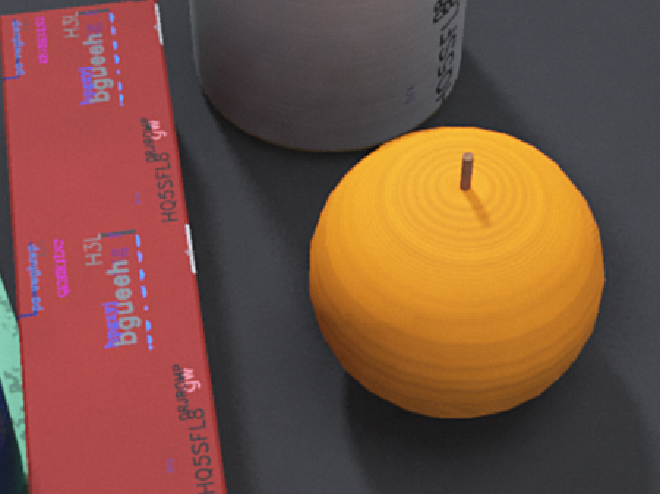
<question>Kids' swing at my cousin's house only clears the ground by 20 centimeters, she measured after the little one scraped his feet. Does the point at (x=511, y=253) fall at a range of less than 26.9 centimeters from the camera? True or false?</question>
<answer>False</answer>
